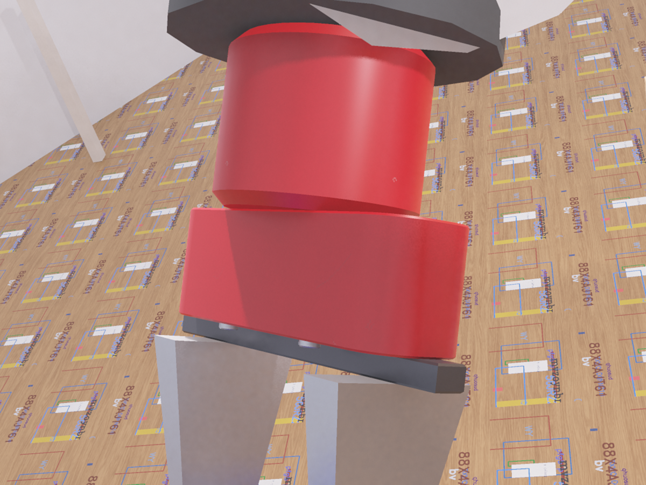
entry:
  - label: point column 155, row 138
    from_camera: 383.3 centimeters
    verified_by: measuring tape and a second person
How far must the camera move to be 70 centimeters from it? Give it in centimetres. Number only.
313.3

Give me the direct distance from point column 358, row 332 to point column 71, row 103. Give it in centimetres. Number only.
360.9

